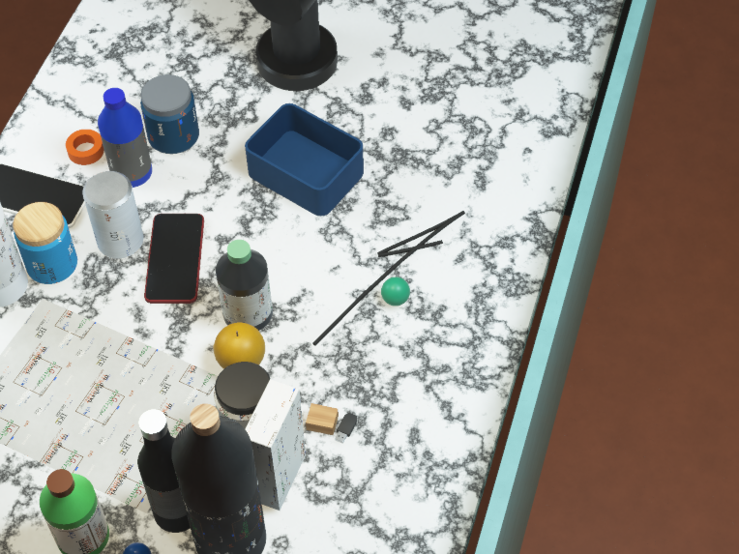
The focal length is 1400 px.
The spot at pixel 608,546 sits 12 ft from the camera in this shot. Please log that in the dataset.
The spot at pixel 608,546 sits 12 ft from the camera.
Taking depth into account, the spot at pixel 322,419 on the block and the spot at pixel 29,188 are 2.6 ft apart.
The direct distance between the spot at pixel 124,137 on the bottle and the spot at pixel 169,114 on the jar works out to 0.4 ft.
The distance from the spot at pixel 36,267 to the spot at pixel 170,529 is 1.9 ft.
